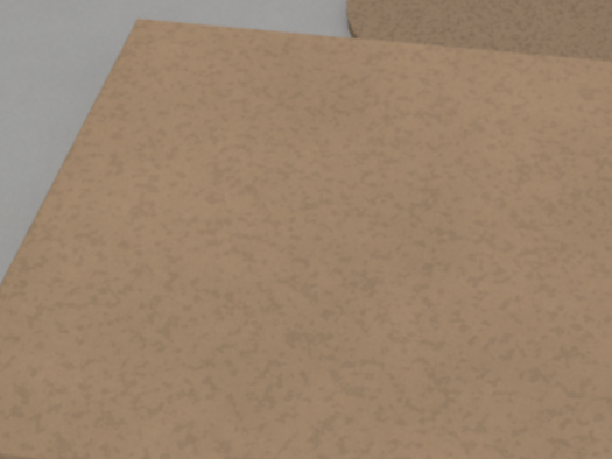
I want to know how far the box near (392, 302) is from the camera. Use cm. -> Around 35.3 centimeters.
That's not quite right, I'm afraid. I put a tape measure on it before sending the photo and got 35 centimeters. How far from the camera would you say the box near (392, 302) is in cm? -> 35 centimeters.
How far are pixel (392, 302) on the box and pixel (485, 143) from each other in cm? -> Around 5.8 centimeters.
